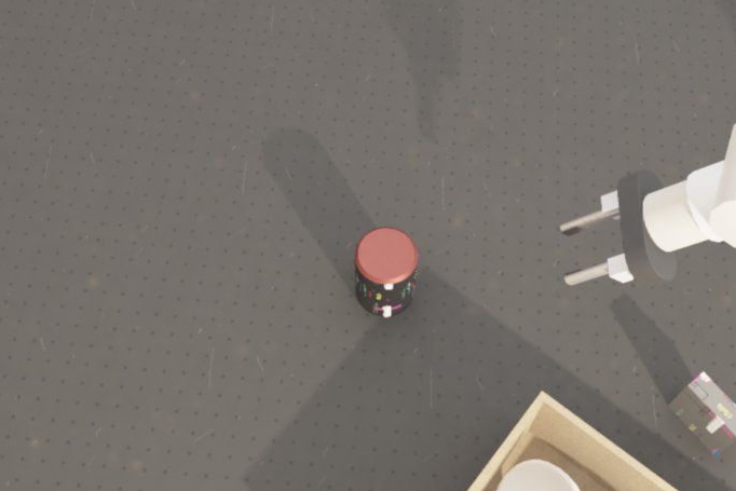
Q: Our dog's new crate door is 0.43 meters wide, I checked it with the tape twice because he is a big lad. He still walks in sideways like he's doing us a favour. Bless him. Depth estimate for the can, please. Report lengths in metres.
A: 1.116 meters.
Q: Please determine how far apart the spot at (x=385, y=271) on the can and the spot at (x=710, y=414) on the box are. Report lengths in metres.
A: 0.397 meters.
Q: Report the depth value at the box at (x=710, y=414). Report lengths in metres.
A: 1.082 meters.
